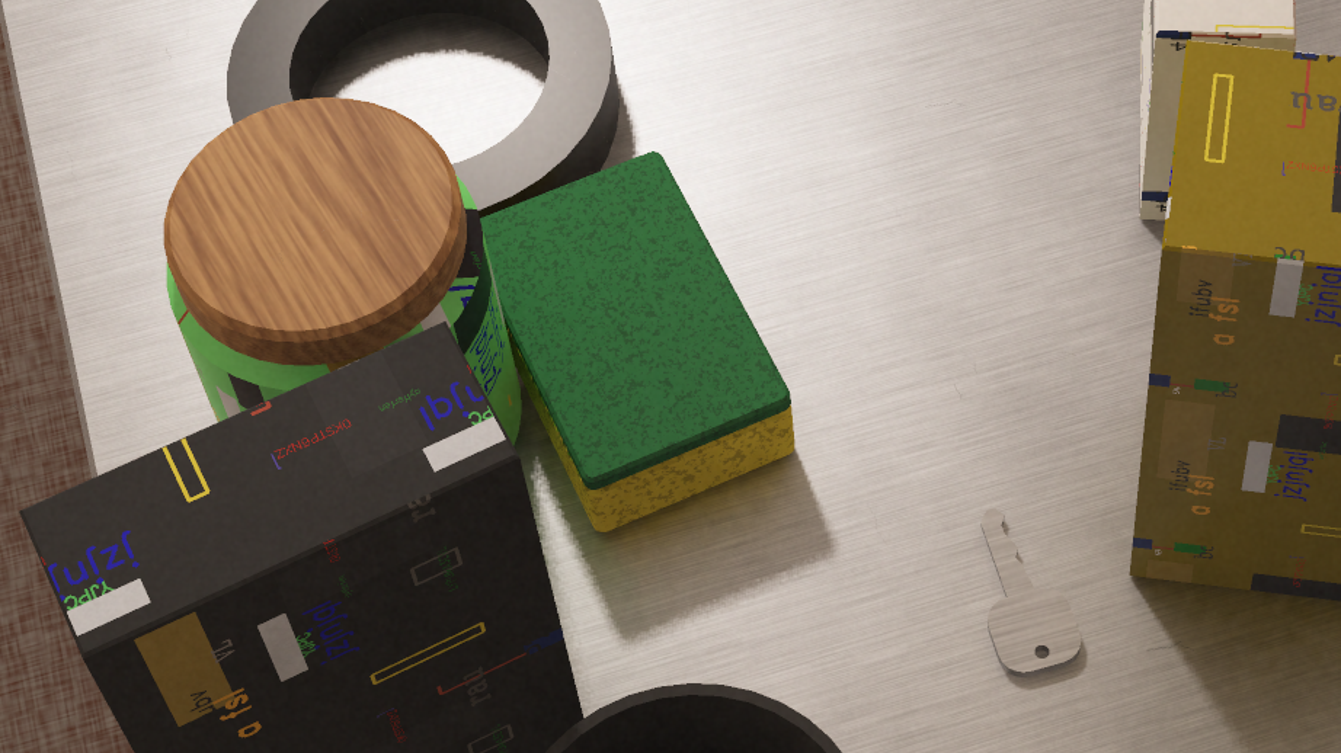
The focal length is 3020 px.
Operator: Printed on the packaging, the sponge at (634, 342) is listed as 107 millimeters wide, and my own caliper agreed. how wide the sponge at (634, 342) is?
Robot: It's 107 millimeters.
